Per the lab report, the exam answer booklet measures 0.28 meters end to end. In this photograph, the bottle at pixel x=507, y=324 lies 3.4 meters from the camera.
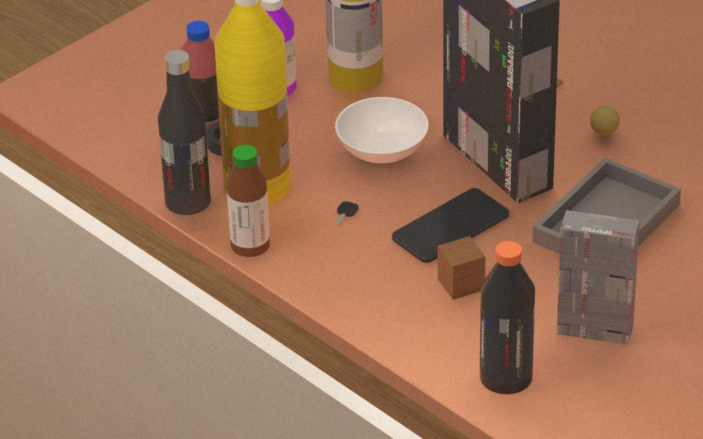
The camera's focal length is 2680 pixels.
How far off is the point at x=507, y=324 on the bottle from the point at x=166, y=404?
0.45 meters.

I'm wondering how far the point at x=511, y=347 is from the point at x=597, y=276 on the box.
0.16 meters.

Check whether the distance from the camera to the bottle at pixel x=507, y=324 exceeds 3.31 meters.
Yes.

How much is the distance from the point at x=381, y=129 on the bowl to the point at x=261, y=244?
0.32 meters.

